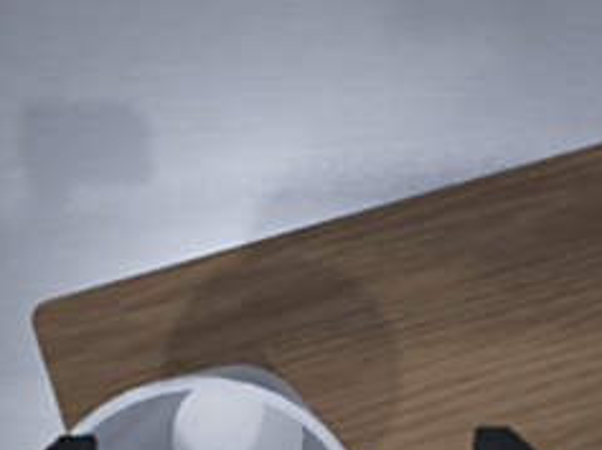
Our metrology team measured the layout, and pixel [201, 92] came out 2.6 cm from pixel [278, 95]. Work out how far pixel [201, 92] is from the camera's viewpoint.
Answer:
Approx. 21.4 cm.
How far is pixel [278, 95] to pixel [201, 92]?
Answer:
2.6 cm.
